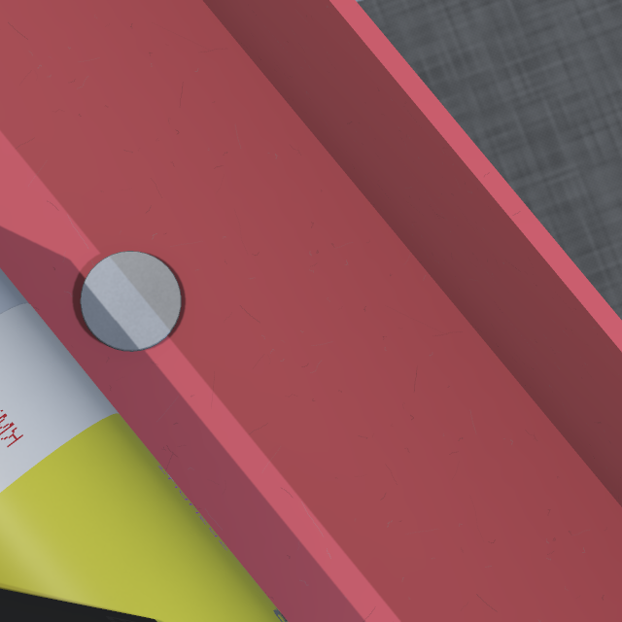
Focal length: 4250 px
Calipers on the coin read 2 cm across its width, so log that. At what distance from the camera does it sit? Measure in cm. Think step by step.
Physical size ≈ 2.0 cm, as given
Endpoints: (81, 301), (181, 301)
Apparent size = 181 - 81 = 100 px
Distance = focal length × physical size / apparent size = 4250 × 2.0 / 100 = 85.0 cm
